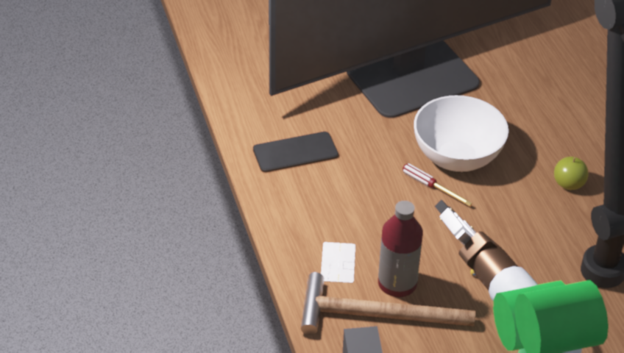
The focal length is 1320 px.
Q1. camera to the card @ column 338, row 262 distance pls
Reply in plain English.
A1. The card @ column 338, row 262 sits 2.2 m from the camera.

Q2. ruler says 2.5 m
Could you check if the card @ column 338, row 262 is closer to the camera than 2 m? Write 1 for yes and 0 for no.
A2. 0

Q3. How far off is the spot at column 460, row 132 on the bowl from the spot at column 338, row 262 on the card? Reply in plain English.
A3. Measured point to point, the spot at column 338, row 262 on the card and the spot at column 460, row 132 on the bowl are 0.4 m apart.

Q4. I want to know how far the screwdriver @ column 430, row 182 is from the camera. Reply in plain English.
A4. Along the camera's viewing axis, the screwdriver @ column 430, row 182 is 2.6 m out.

